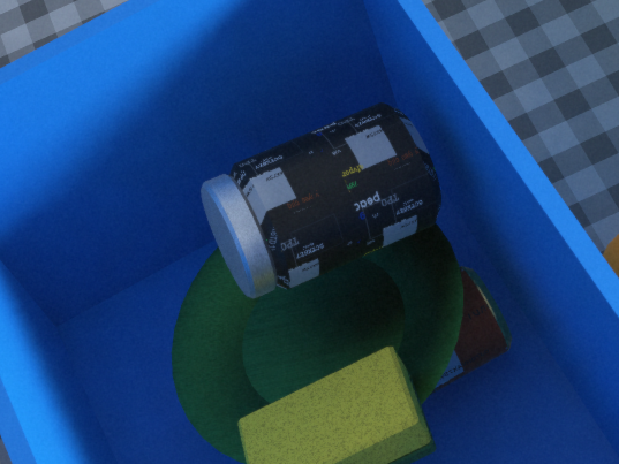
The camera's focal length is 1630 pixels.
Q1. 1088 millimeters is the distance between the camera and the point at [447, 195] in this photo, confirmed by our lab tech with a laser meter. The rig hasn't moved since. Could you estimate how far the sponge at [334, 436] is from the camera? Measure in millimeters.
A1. 890

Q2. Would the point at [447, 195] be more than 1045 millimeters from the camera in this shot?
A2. yes

